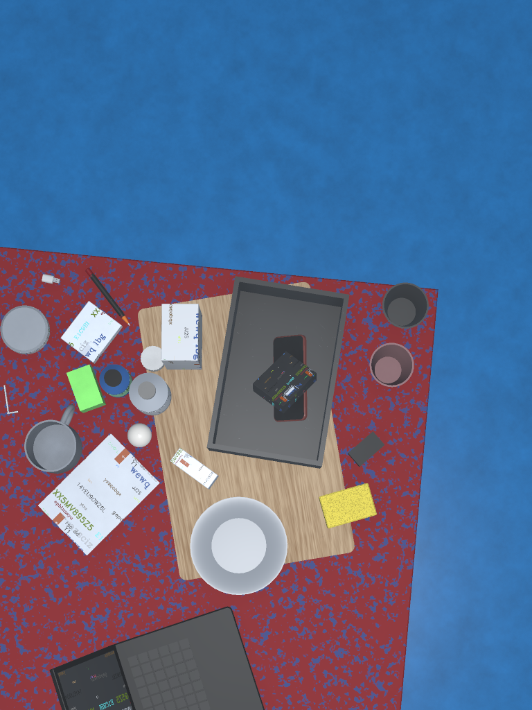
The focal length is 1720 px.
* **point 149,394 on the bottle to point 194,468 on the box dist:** 0.5 feet.
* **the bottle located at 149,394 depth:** 9.6 feet.
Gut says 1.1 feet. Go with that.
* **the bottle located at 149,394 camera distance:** 9.6 feet.
